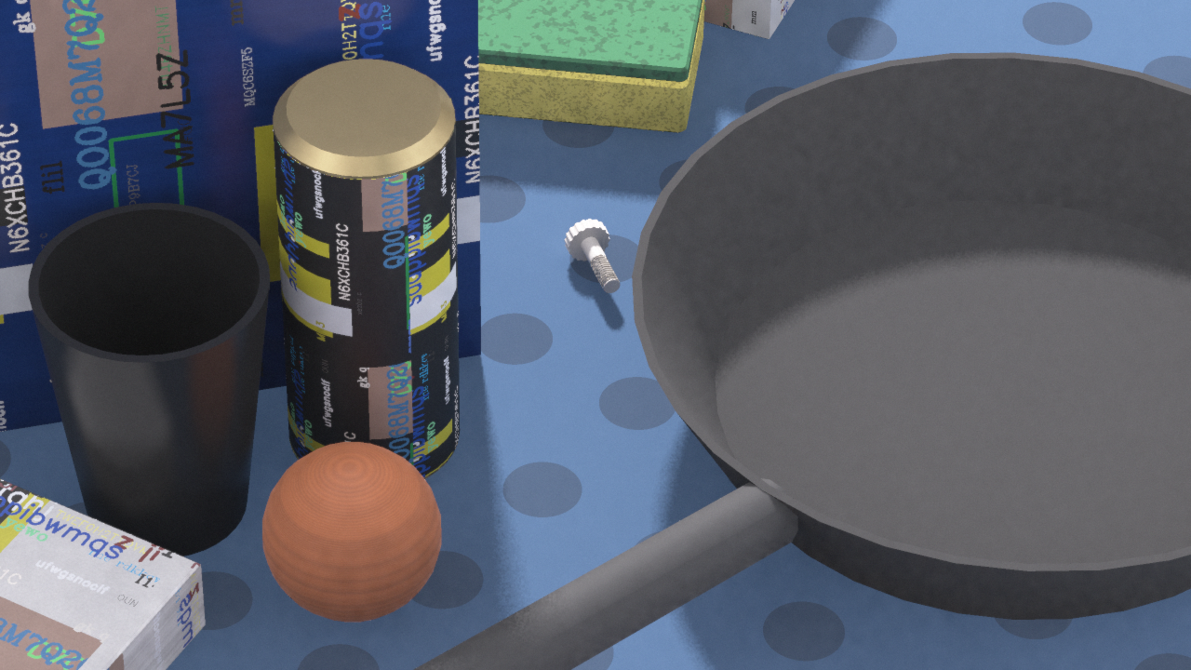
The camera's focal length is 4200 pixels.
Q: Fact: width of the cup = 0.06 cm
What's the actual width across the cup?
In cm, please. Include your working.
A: 0.06 cm can't be right, so I'll go by the picture.
Depth ≈ 123.0 cm
Opposite edges: (47, 366), (257, 388)
Apparent size = √((257 − 47)² + (388 − 366)²) = 211 px
Actual size = depth × apparent size ÷ focal length = 123.0 × 211 ÷ 4200 = 6.2 cm
